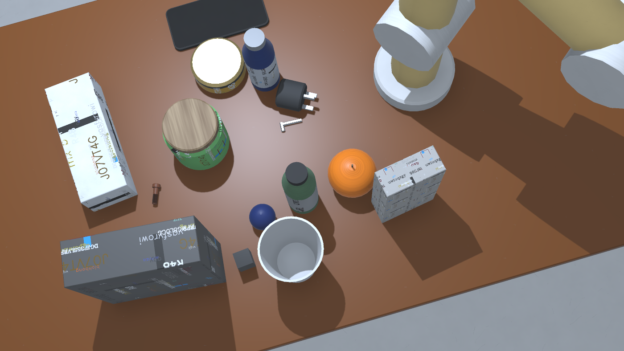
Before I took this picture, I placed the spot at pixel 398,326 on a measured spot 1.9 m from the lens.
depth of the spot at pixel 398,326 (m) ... 1.9
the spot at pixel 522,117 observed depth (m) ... 1.12
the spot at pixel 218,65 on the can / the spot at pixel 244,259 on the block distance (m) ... 0.3
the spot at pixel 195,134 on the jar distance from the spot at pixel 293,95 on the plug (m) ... 0.16
